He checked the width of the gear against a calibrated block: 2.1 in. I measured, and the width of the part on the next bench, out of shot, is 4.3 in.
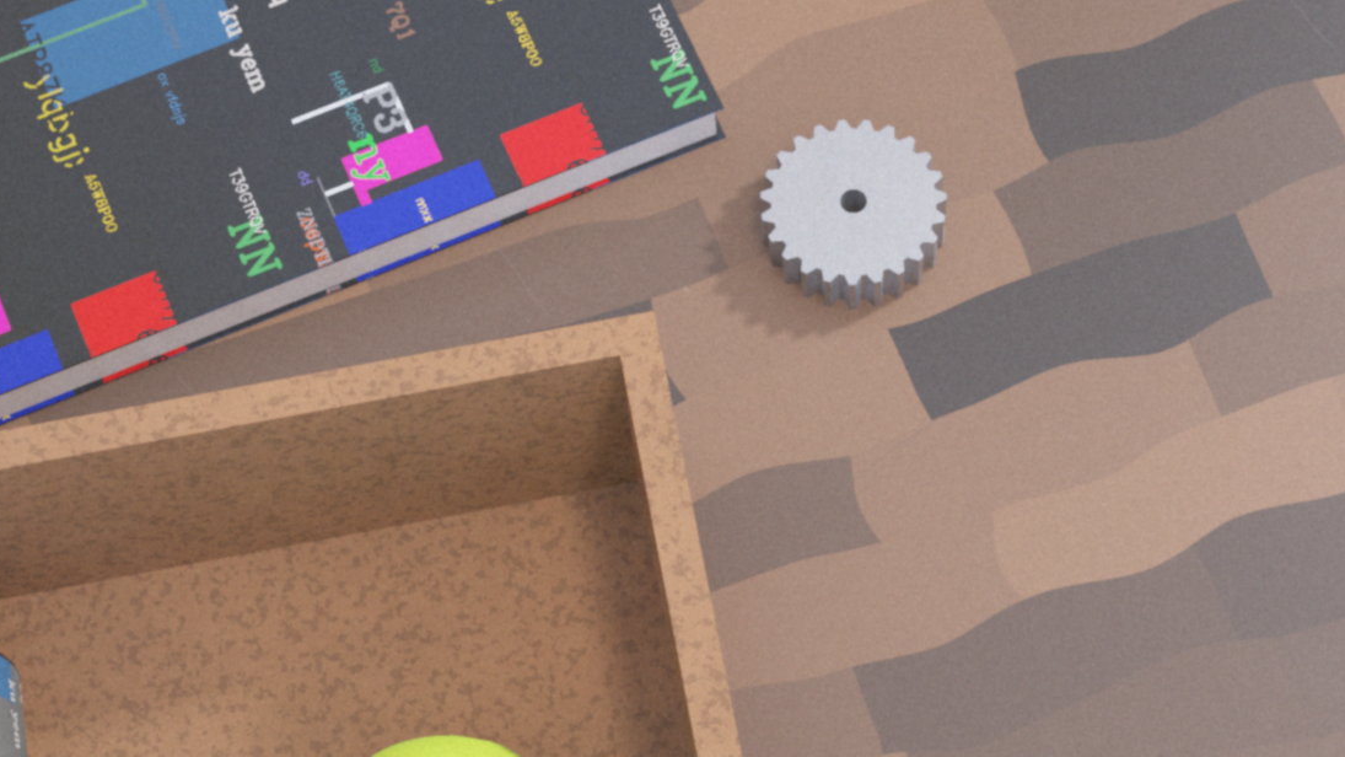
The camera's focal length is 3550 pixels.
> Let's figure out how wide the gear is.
2.1 in
